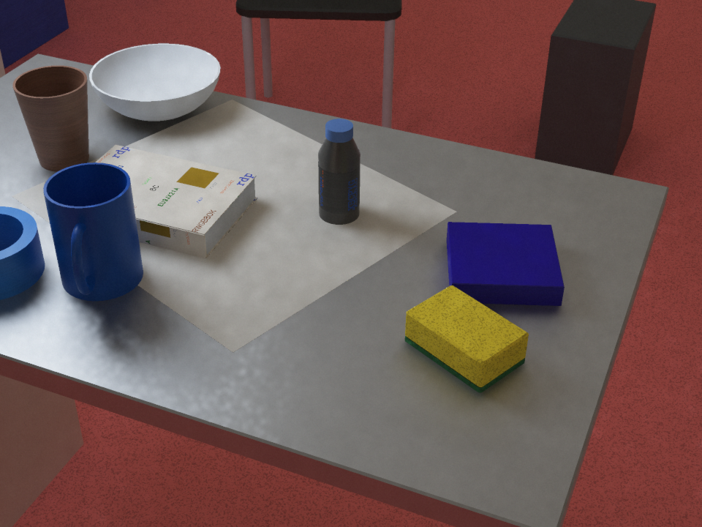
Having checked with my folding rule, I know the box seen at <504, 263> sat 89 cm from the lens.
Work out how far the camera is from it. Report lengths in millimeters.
890 mm
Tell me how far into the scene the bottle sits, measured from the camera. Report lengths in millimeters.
About 940 mm
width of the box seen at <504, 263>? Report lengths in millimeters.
About 97 mm
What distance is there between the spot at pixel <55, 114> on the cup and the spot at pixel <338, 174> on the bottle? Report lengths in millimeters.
About 291 mm
